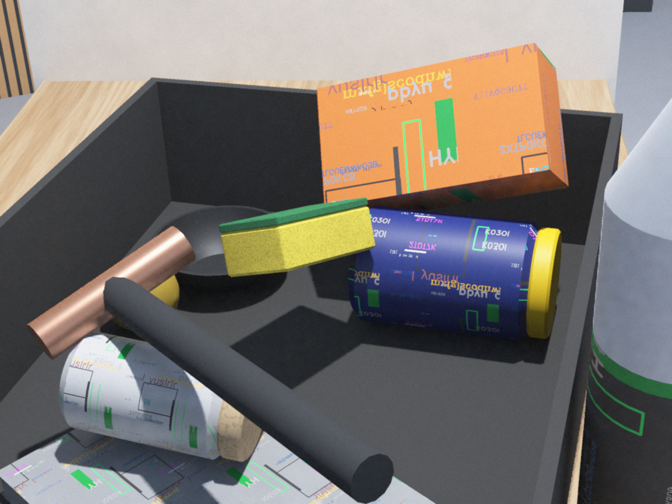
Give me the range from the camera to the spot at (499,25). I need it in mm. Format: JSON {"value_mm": 1252}
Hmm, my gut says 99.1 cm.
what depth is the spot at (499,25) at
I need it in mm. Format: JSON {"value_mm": 1252}
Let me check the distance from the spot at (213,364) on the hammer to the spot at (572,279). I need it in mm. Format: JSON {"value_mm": 395}
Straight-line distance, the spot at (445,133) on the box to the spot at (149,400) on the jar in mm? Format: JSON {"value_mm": 294}
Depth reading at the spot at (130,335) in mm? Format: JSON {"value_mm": 875}
